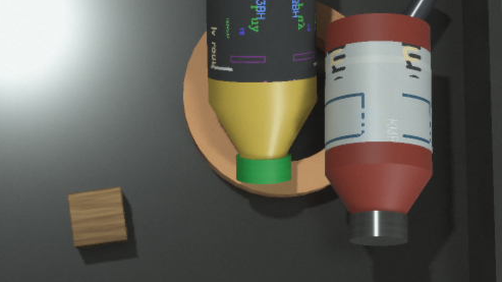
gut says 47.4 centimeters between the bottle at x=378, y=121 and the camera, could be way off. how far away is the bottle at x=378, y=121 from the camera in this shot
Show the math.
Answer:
True span ≈ 5.4 cm
Opposite edges: (325, 129), (431, 129)
Apparent span = 431 - 325 = 106 px
Focal length ≈ 1480 px
Depth = focal length · true span / apparent span = 1480 · 5.4 / 106 = 75.4 cm
